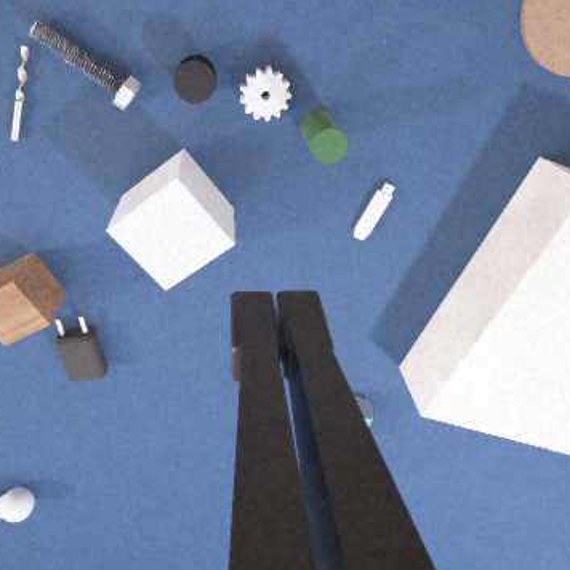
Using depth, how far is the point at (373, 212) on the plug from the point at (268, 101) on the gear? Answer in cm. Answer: 11.4
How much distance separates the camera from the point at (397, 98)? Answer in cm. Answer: 32.6
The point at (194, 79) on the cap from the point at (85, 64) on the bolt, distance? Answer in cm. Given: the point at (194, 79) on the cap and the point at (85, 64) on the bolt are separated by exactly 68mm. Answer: 6.8
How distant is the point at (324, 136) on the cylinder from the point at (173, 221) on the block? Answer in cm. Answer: 10.3
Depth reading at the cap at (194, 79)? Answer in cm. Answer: 27.9
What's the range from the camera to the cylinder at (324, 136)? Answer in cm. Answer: 28.5
